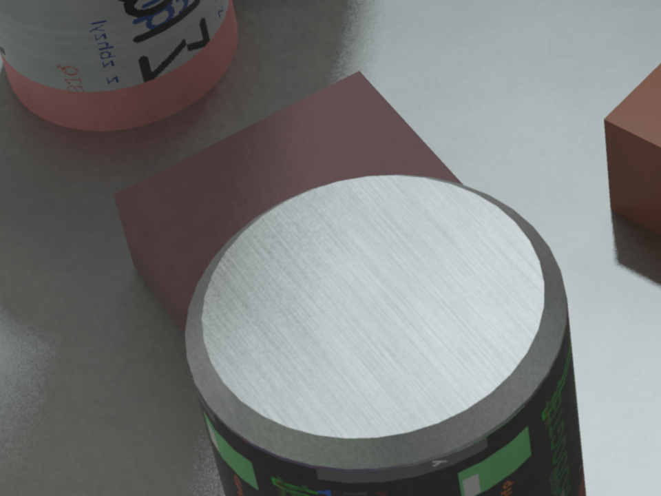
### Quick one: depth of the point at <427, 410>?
In camera coordinates, the point at <427, 410> has a depth of 17.8in.

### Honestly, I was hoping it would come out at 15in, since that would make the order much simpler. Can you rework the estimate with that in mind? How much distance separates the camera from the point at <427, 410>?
Along the camera's viewing axis, the point at <427, 410> is 17.8in out.

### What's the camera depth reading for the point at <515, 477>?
The point at <515, 477> sits 18.4in from the camera.

